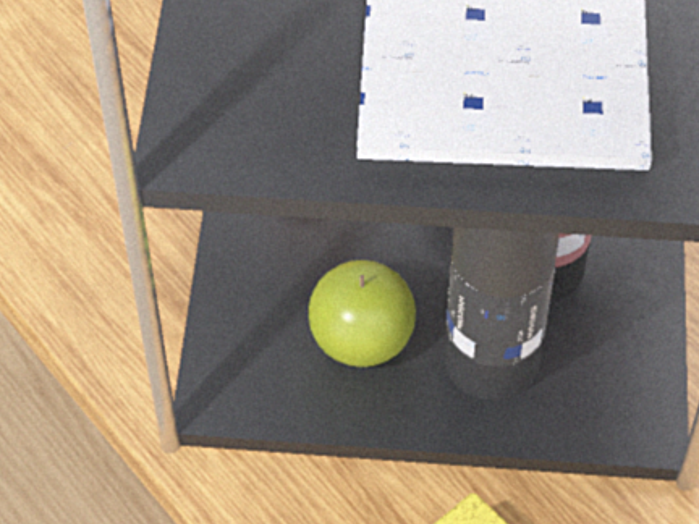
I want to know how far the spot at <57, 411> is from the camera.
About 76 inches
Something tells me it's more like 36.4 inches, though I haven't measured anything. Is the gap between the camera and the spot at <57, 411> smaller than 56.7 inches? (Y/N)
N
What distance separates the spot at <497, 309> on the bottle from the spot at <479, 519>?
About 4.9 inches
